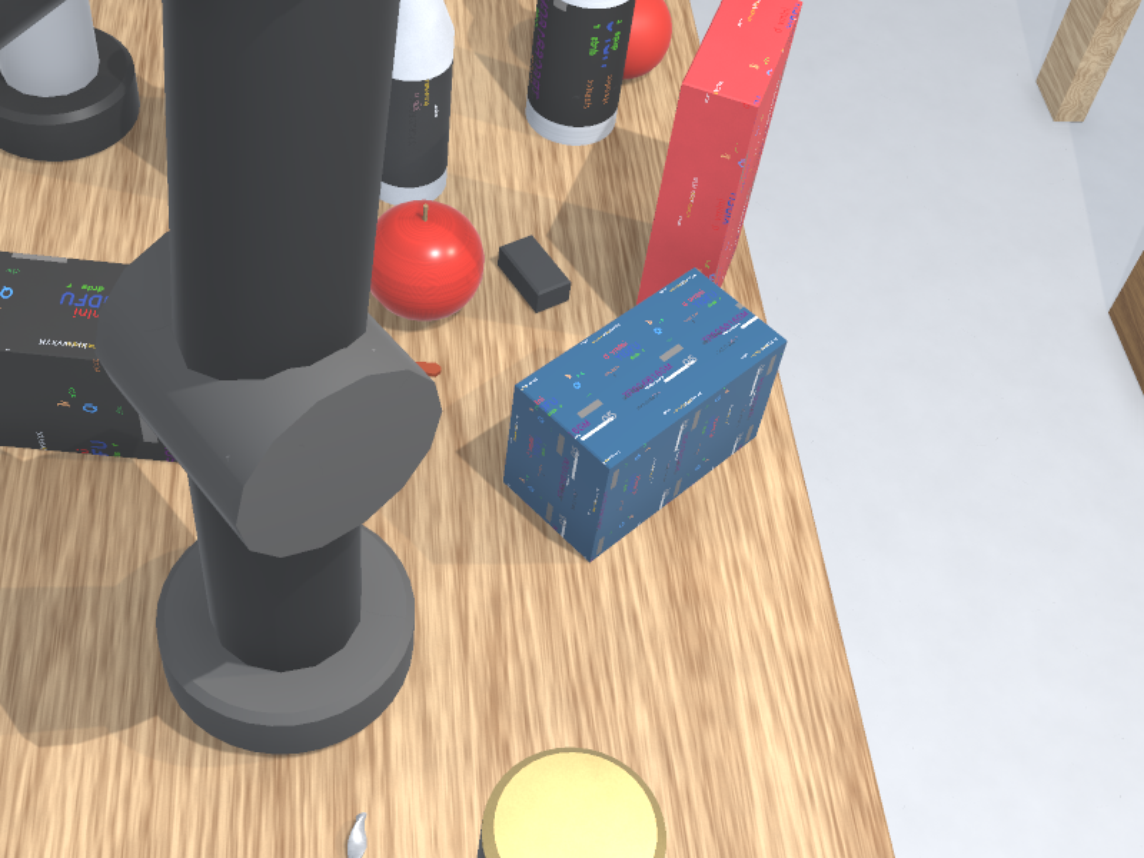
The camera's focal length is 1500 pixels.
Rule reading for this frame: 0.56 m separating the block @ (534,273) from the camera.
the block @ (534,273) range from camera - 0.56 m.
